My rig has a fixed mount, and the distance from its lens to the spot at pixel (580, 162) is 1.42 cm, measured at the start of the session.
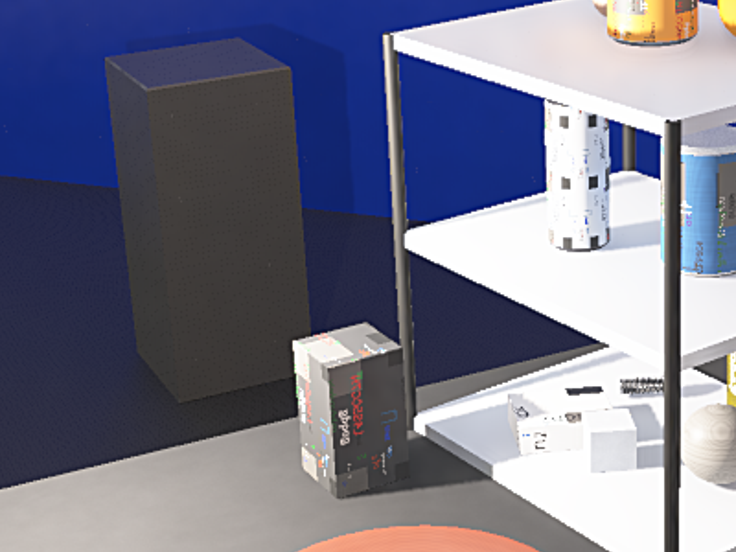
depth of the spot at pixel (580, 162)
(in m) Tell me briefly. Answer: It looks closer to 1.42 metres, so I'd double-check that 1.42 cm.
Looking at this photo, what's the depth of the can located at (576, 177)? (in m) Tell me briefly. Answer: About 1.43 metres.
